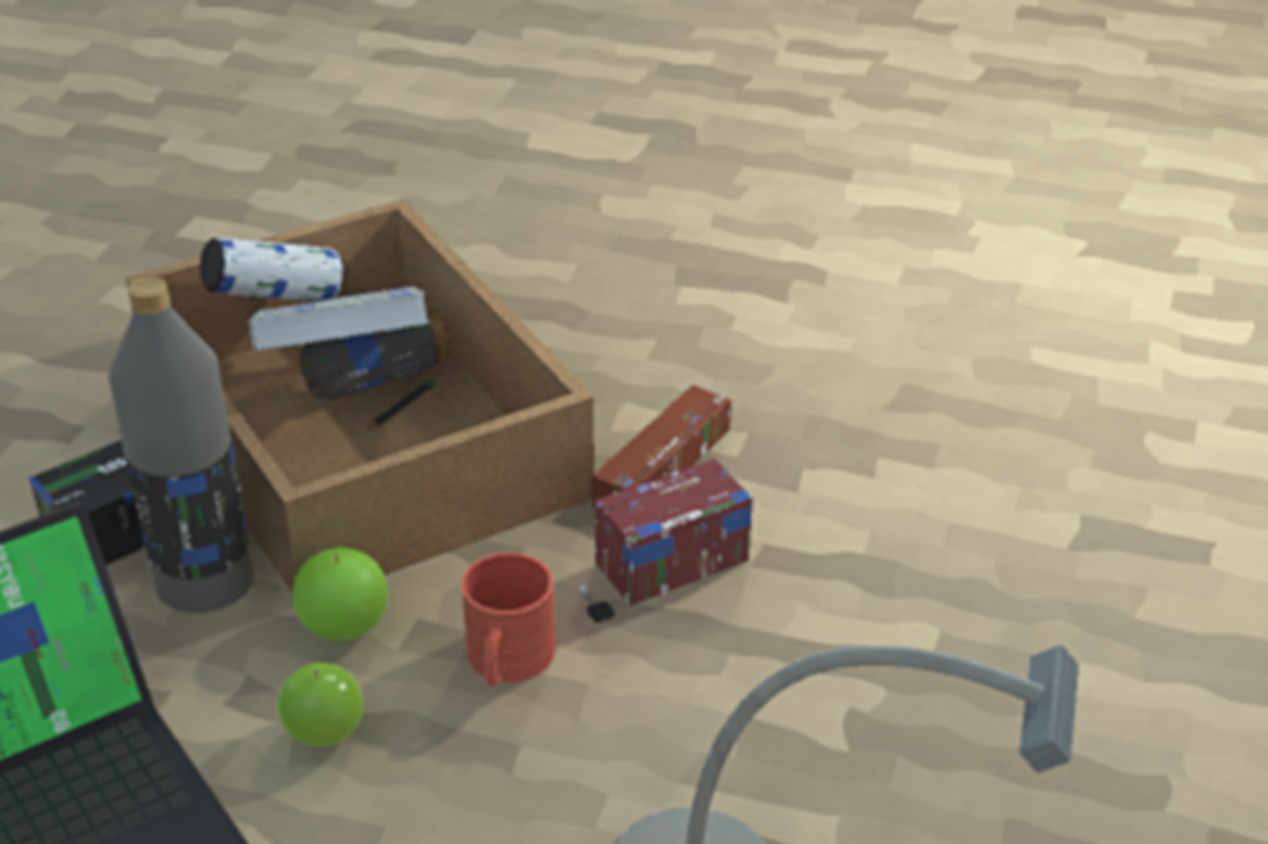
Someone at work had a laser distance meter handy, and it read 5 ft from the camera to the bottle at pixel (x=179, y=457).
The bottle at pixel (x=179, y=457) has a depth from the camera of 5 ft.
